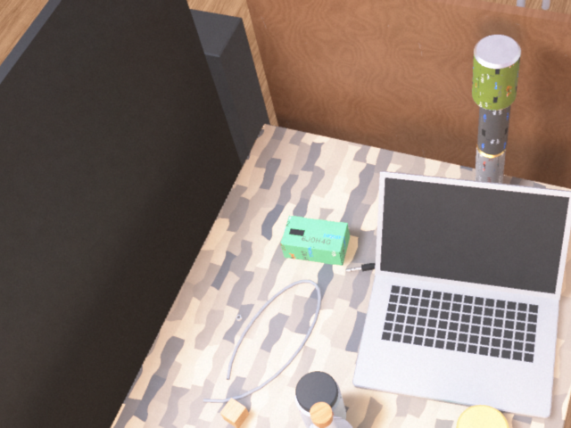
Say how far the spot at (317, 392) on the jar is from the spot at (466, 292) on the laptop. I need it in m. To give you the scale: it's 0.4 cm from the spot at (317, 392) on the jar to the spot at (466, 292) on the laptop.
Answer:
It looks closer to 0.4 metres, so I'd double-check that 0.4 cm.
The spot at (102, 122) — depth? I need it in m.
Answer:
1.4 metres.
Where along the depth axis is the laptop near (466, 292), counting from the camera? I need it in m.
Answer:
1.5 metres.
